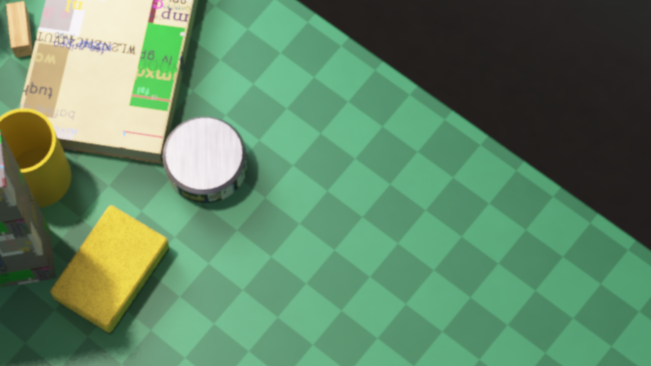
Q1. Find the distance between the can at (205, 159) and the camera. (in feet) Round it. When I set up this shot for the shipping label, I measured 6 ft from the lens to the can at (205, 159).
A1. 6

